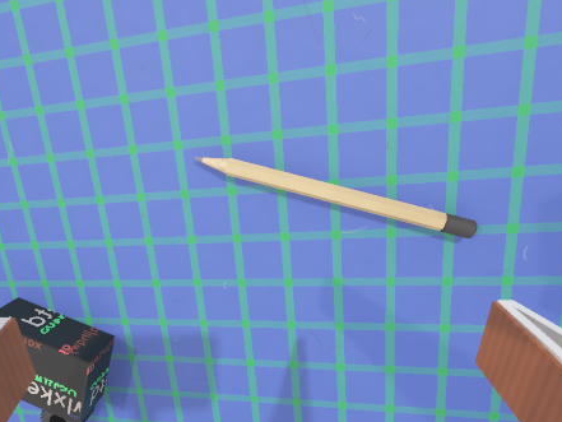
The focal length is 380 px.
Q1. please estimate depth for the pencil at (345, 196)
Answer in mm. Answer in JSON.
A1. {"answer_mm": 191}

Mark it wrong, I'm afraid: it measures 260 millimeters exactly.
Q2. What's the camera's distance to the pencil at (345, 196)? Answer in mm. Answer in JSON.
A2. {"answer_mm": 260}

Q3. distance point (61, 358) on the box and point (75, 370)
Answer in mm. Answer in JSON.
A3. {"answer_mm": 15}

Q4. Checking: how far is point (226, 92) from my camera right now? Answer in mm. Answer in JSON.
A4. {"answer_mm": 263}

